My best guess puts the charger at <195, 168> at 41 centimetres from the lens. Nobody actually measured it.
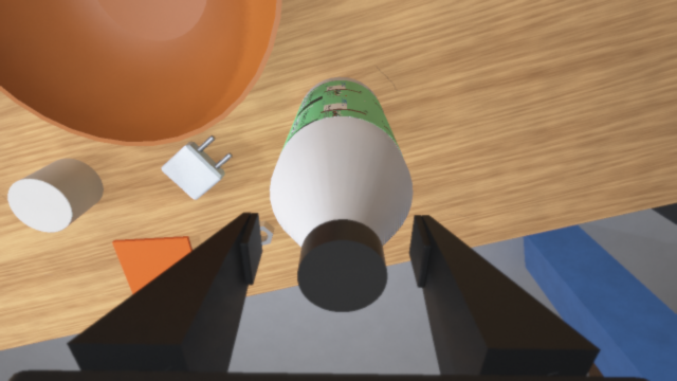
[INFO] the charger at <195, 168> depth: 30 centimetres
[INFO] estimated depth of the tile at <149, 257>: 35 centimetres
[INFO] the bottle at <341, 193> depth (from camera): 14 centimetres
